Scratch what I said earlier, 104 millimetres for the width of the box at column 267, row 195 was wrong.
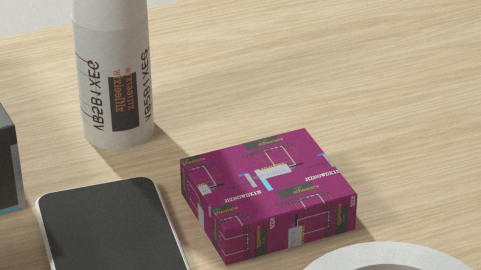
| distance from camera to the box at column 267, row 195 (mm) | 764 |
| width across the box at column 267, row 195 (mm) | 91 |
